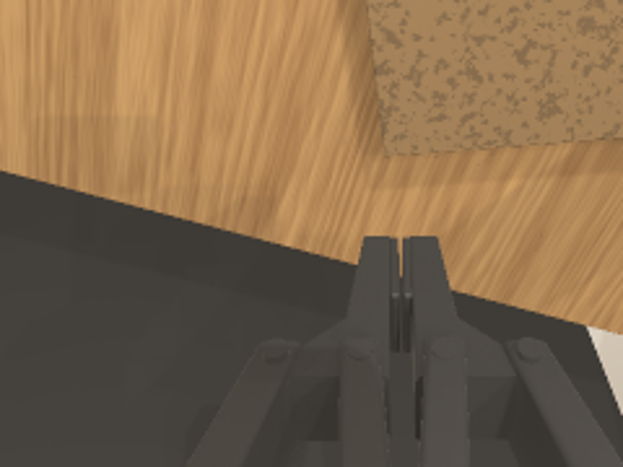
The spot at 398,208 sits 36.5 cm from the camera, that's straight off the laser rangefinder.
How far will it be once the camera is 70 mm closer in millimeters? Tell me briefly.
It works out to 295 mm.
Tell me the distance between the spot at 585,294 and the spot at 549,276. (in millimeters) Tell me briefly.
Straight line: 35 mm.
